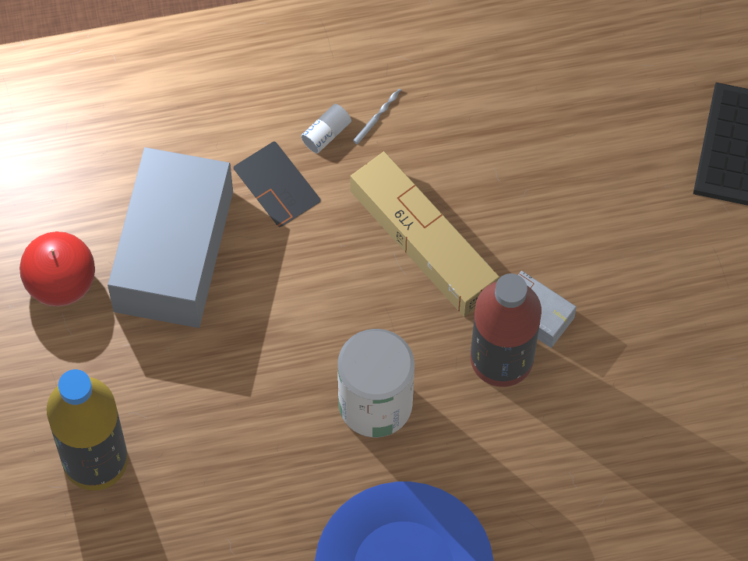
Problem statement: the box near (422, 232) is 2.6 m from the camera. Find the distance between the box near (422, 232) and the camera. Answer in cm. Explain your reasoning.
Distance = 260.0 cm (your figure)
There's nothing to calculate: the depth is 260.0 cm.
